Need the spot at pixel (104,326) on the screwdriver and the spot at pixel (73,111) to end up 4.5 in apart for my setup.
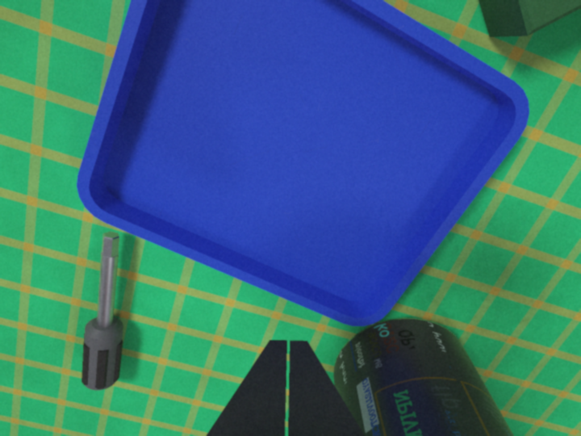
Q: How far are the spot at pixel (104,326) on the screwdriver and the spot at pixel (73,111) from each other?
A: My estimate is 4.1 in.
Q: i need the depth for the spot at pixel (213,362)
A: 8.8 in or so.
